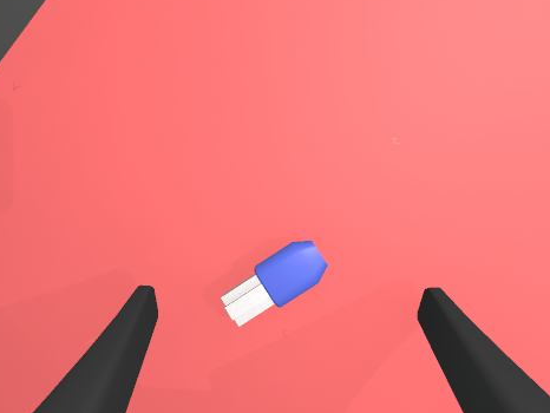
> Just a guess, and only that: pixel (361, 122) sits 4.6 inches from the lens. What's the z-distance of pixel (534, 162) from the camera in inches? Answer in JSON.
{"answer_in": 4.9}
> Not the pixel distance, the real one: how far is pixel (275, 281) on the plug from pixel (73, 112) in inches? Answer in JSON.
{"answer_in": 3.9}
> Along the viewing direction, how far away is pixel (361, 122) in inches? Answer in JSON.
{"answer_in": 5}
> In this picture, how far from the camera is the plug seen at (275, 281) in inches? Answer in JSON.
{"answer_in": 4.6}
